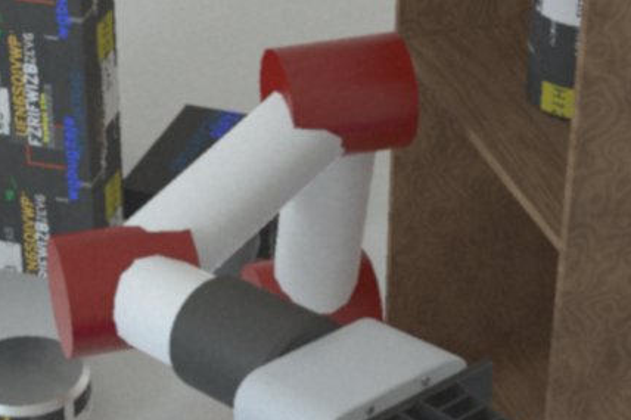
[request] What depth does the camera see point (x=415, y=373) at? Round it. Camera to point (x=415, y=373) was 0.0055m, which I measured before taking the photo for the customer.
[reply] I think there's been a mix-up: it looks like 0.87m, not 0.0055m.
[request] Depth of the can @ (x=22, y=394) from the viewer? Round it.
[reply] 1.2m.
